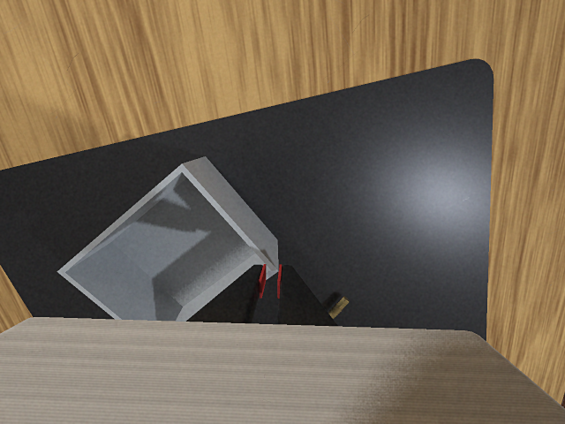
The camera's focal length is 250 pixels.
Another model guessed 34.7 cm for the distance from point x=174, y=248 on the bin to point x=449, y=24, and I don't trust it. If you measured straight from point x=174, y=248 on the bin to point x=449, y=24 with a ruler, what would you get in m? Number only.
0.272
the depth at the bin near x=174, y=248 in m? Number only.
0.218
